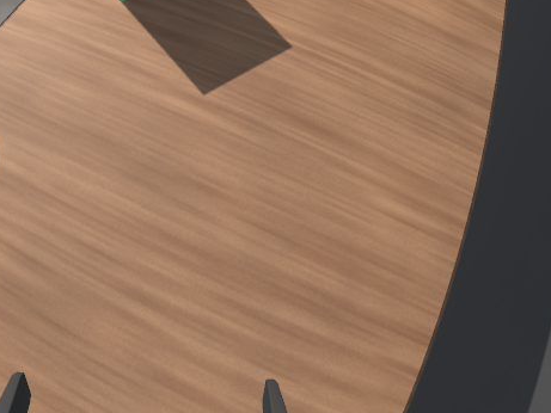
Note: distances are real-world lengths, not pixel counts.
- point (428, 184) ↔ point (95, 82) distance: 123 millimeters
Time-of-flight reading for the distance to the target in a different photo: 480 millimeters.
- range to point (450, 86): 189 millimeters
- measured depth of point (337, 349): 147 millimeters
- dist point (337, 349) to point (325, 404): 17 millimeters
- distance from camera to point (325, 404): 141 millimeters
